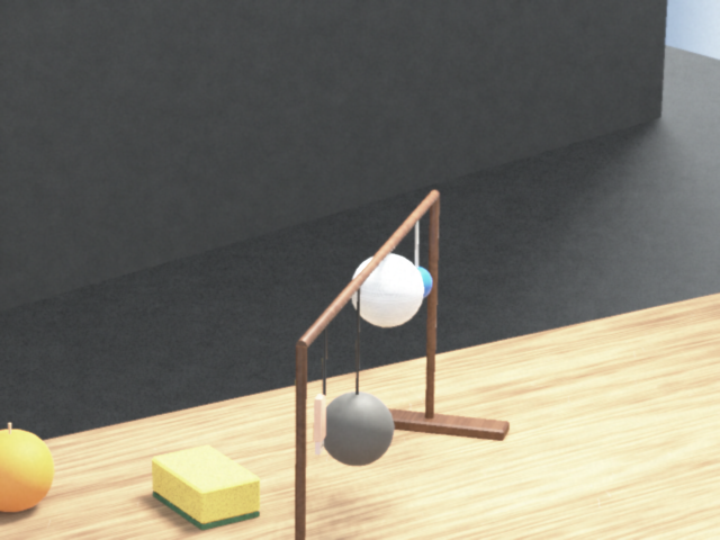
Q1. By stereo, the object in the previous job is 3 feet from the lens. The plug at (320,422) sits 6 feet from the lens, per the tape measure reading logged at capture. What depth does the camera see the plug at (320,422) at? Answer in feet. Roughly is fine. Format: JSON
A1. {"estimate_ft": 6}

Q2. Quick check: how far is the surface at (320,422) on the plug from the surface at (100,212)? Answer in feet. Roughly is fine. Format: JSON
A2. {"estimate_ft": 11}

